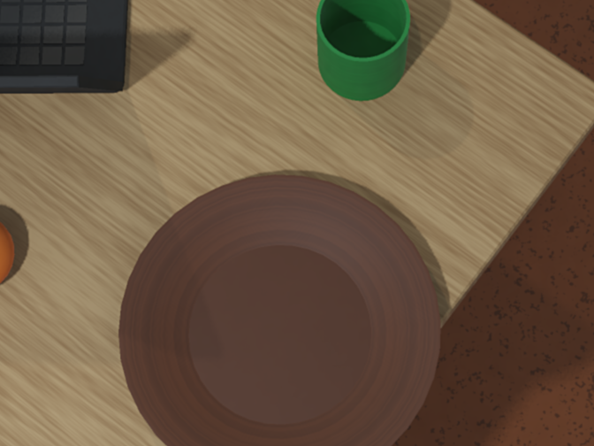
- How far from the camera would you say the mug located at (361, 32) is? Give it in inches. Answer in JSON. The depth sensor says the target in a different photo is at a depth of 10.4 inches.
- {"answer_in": 47.3}
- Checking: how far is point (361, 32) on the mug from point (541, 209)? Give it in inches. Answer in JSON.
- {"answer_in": 29.2}
